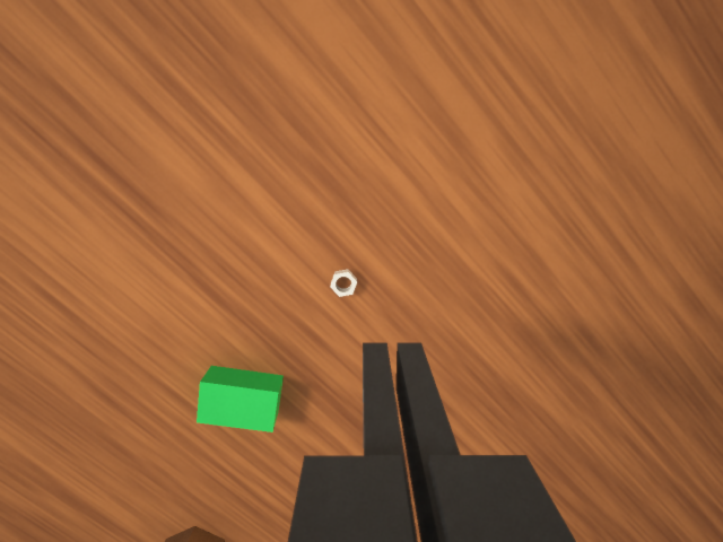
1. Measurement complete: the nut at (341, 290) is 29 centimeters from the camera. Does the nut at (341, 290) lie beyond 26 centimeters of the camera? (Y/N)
Y
